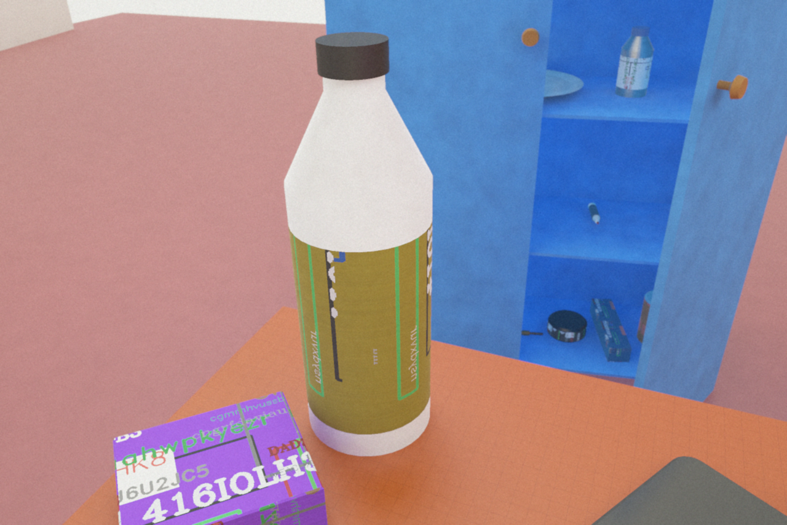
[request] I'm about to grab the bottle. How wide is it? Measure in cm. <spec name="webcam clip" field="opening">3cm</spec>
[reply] 6cm
